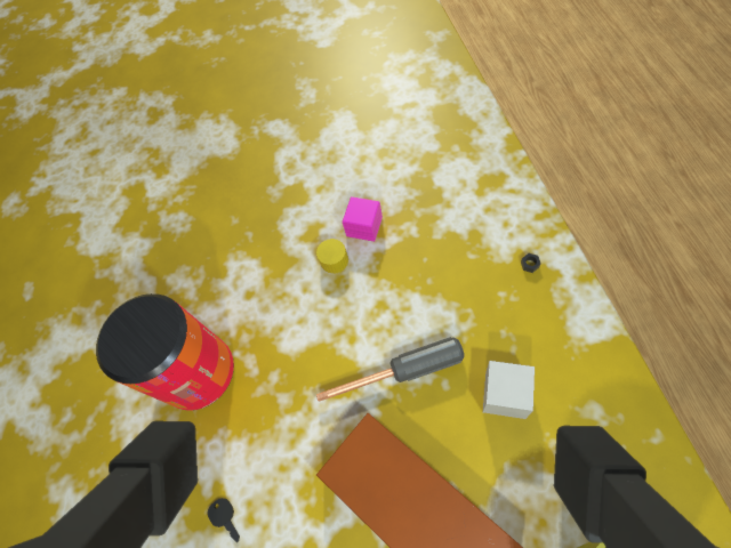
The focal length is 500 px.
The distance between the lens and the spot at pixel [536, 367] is 0.444 m.
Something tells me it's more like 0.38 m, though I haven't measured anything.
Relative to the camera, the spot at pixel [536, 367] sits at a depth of 0.444 m.
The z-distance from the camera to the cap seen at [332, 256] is 0.497 m.
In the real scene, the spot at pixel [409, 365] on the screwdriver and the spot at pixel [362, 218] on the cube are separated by 0.156 m, point to point.
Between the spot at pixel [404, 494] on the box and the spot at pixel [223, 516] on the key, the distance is 0.159 m.
